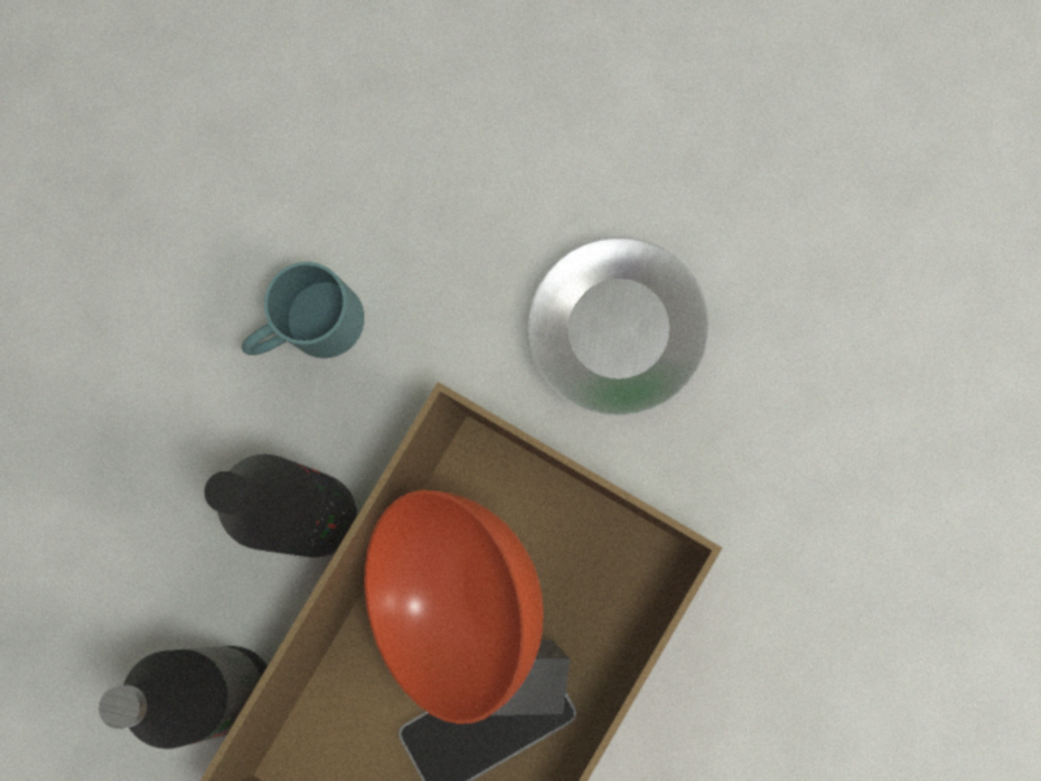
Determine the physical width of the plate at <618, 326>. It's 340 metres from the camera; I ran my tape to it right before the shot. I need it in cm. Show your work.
340 metres can't be right, so I'll go by the picture.
Distance ~ 149.0 cm
Edge pixels: (554, 390), (681, 263)
Span in the image = sqrt((681 - 554)**2 + (390 - 263)**2) = 180 px
Focal length ~ 1690 px
Actual span = distance * span in the image / focal length = 149.0 * 180 / 1690 = 15.9 cm
